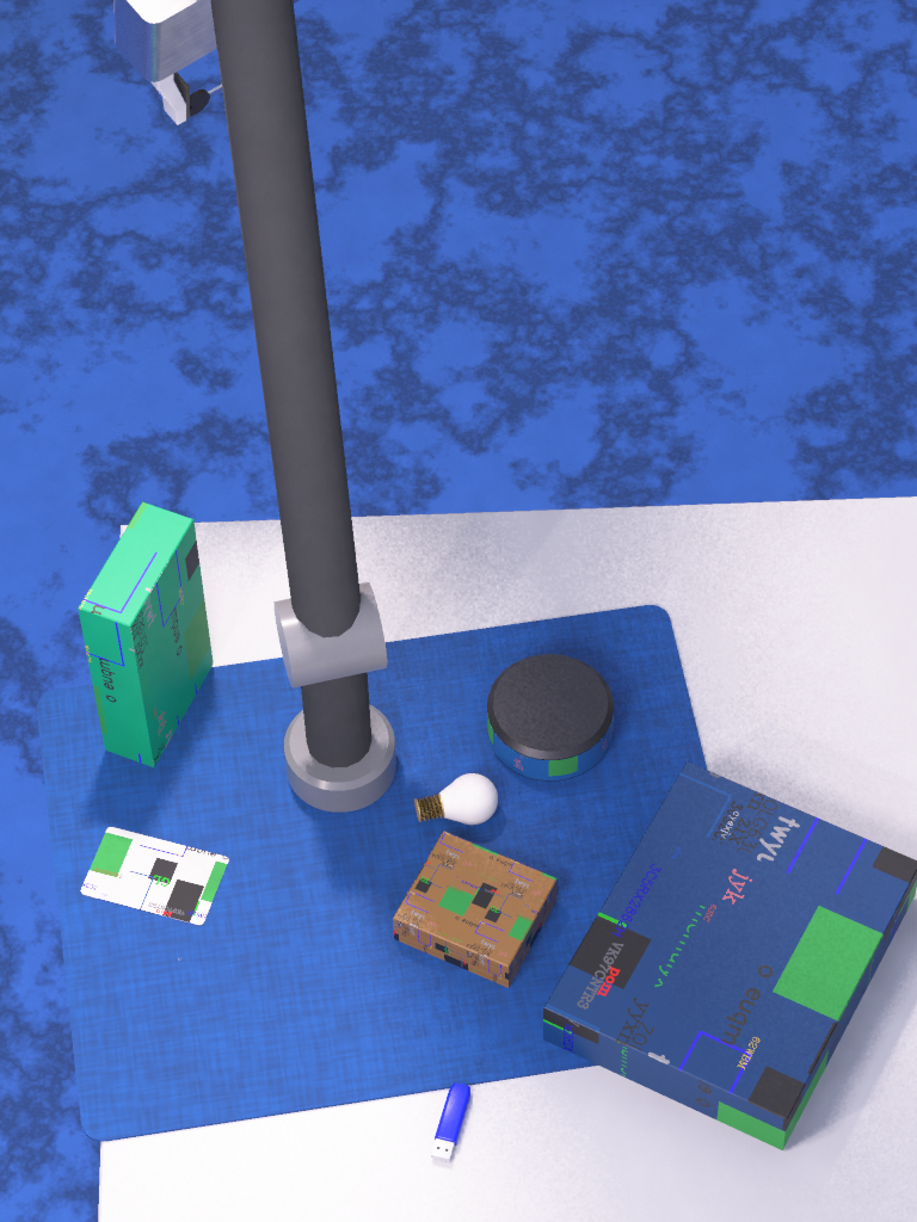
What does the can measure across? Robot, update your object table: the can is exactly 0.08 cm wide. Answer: 0.08 cm can't be right. It looks like about 0.08 m.
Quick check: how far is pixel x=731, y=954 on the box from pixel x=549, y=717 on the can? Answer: 0.22 m
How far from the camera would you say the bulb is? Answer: 2.16 m
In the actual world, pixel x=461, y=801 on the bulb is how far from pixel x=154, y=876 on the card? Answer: 0.21 m
